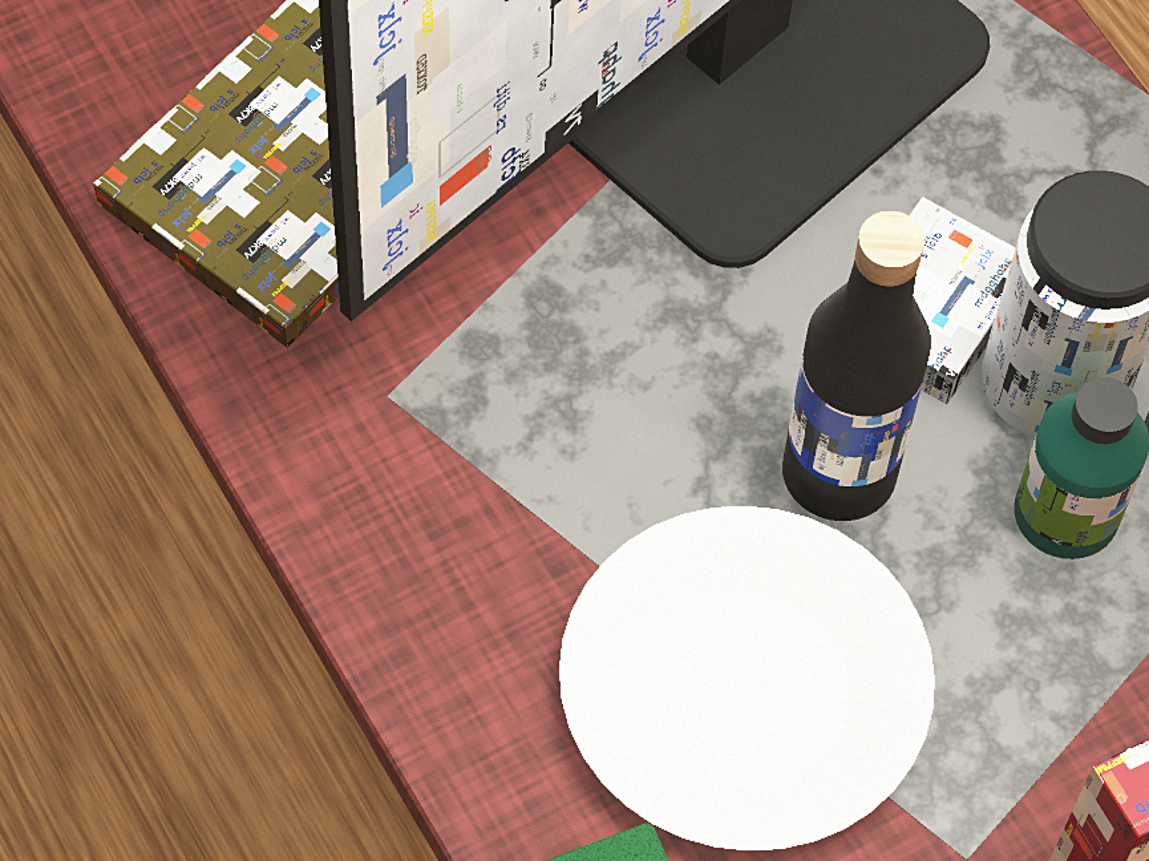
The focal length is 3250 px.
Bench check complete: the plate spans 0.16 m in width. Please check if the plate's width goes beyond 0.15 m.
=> Yes
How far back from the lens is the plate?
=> About 1.41 m
